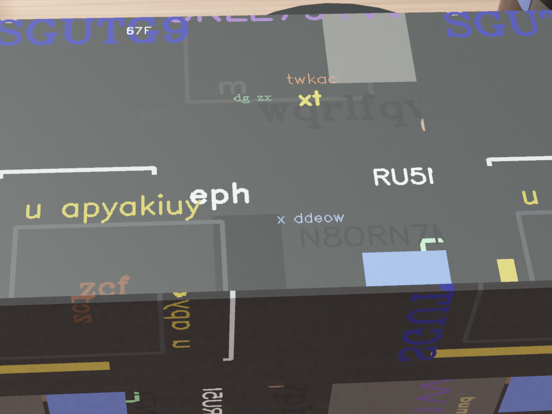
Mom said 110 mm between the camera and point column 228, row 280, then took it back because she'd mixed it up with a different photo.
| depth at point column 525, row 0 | 442 mm |
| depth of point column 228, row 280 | 193 mm |
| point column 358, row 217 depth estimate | 200 mm |
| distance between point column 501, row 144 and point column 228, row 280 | 52 mm |
